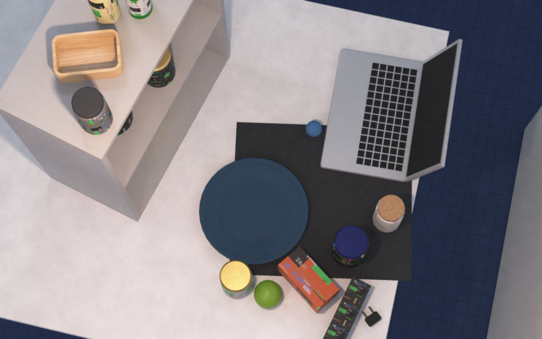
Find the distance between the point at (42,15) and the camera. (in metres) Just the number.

2.72

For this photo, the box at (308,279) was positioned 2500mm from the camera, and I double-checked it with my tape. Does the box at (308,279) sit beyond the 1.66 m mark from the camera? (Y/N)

Y

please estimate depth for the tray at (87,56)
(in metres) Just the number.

2.14

